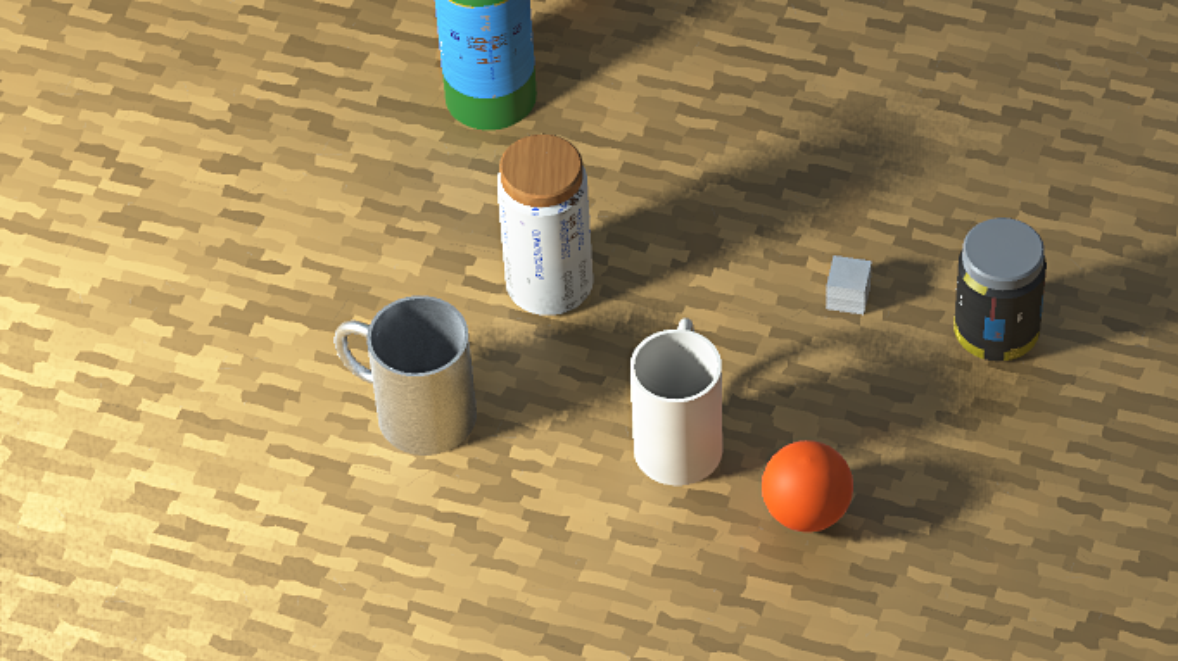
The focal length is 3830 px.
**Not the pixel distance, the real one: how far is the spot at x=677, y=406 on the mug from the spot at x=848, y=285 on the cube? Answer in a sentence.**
It's about 23 centimetres.

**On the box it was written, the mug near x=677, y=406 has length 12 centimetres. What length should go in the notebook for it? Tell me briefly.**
12 centimetres end to end.

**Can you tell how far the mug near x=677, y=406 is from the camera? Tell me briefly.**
283 centimetres.

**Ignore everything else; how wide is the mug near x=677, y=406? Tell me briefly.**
7 centimetres wide.

